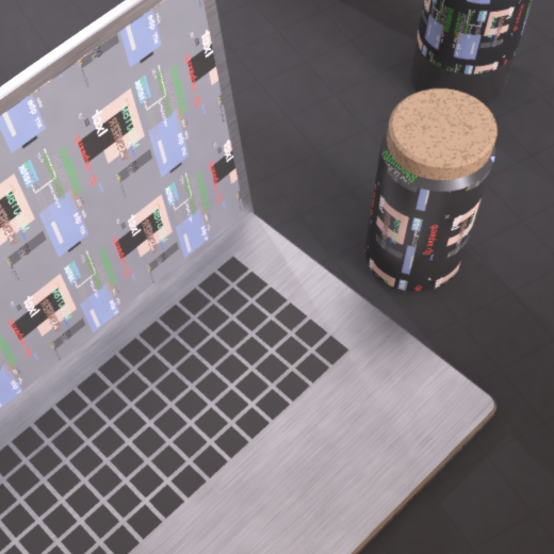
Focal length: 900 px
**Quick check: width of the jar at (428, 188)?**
6.6 centimeters.

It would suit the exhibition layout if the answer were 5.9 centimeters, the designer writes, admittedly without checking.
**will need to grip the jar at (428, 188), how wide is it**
6.6 centimeters.

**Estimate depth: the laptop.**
61.5 centimeters.

